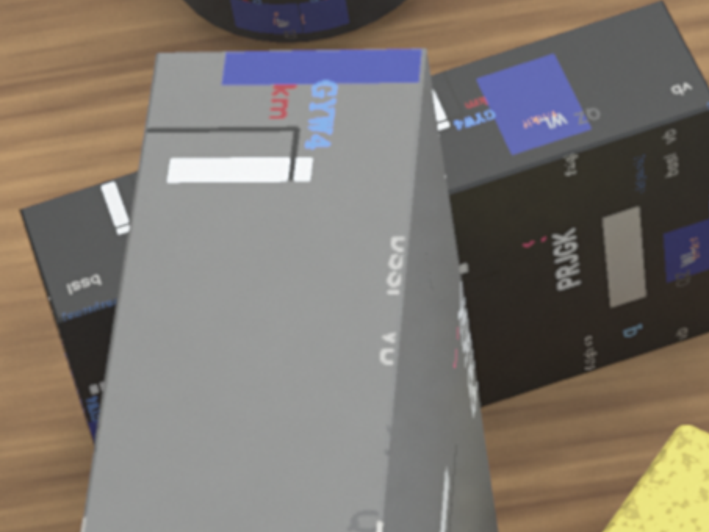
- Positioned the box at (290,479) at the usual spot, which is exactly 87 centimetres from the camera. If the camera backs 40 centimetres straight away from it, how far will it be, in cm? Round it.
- 127 centimetres.
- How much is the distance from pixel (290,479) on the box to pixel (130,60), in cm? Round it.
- 49 centimetres.
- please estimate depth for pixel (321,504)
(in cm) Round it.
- 86 centimetres.
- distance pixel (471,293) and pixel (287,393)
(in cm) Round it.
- 27 centimetres.
